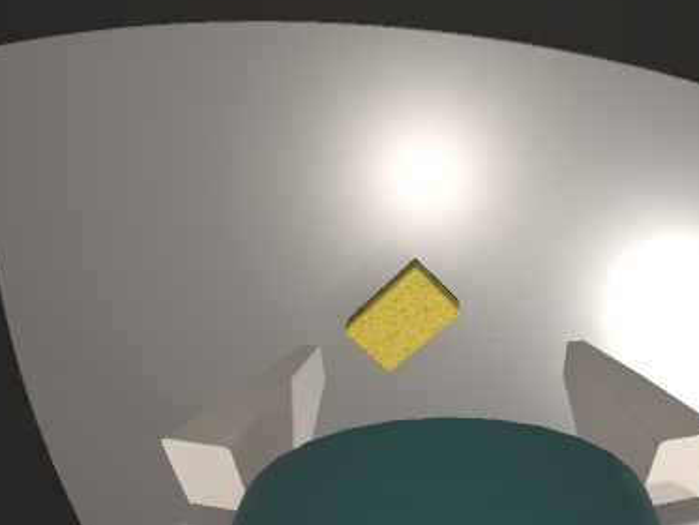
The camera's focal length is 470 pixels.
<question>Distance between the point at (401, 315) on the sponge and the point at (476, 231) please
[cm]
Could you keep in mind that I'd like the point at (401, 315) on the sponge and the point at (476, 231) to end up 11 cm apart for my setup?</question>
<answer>9.7 cm</answer>
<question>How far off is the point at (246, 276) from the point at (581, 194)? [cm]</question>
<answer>31.4 cm</answer>
